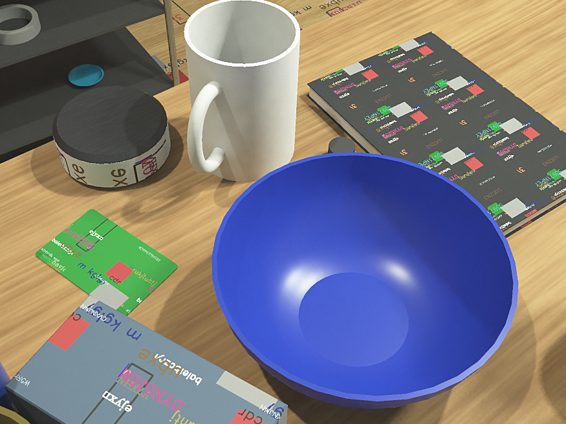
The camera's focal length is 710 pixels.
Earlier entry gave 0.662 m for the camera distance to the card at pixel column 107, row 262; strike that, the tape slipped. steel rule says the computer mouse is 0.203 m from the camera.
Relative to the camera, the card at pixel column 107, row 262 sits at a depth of 0.491 m.
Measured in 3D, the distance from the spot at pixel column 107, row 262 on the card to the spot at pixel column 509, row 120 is 0.338 m.
